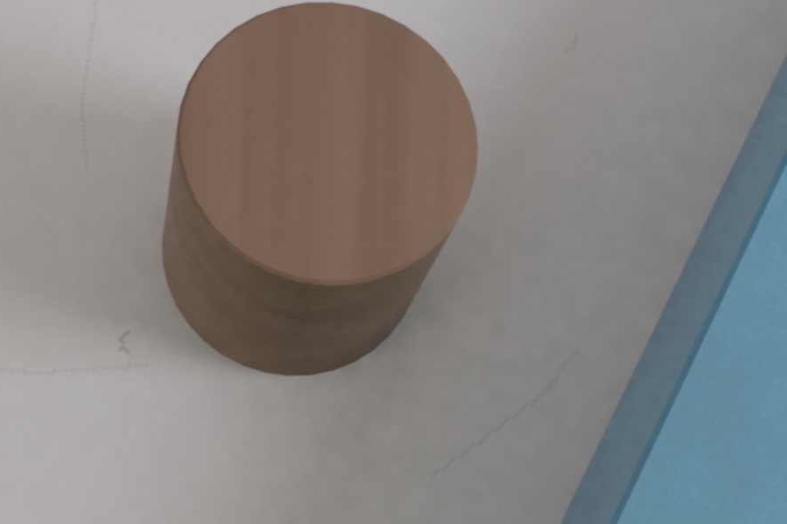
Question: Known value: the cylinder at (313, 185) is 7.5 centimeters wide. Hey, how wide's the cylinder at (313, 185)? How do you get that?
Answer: True span = 7.5 cm (as stated)
Answer: 7.5 cm
